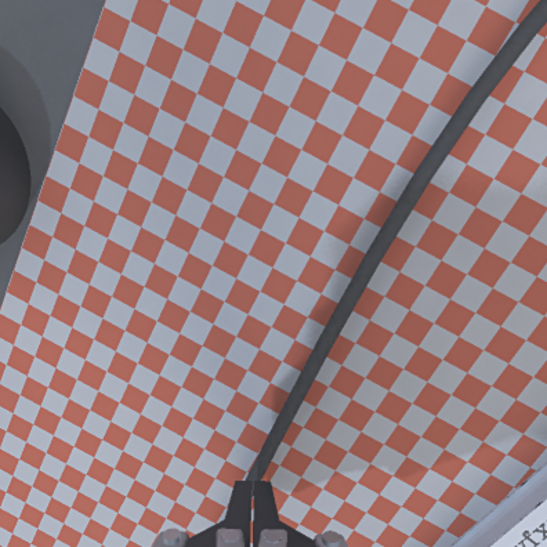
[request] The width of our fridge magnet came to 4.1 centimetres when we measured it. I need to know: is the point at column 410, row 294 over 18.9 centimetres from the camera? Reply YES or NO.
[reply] NO
